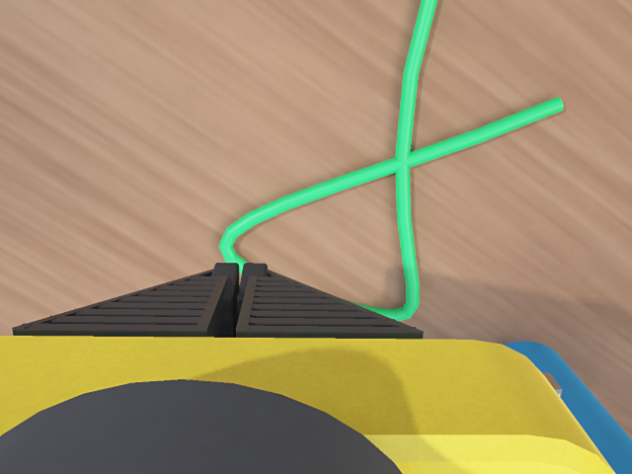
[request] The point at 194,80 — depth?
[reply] 214 millimeters
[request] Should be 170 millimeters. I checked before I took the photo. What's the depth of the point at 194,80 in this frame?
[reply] 170 millimeters
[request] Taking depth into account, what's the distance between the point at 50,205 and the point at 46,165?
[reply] 13 millimeters
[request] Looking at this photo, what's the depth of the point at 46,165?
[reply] 176 millimeters
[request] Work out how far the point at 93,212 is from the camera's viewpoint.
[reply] 181 millimeters
